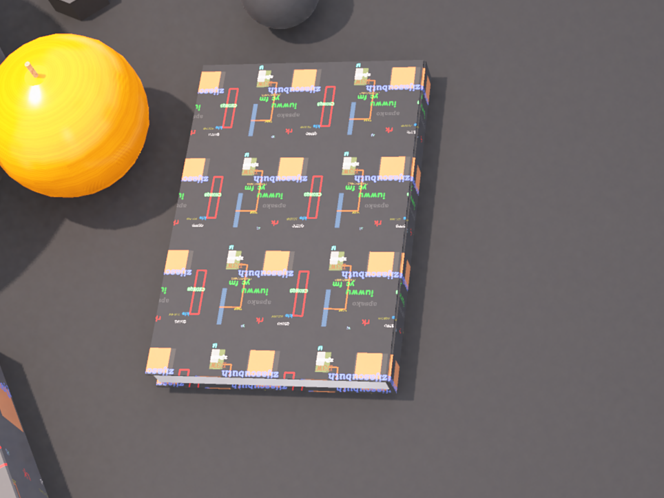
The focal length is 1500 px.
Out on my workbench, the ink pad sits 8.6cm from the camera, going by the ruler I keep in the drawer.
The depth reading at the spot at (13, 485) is 66cm.
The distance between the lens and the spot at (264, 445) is 69cm.
